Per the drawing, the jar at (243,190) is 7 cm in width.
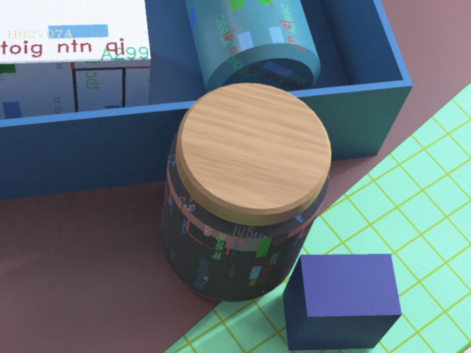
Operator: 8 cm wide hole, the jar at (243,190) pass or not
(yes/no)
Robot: yes
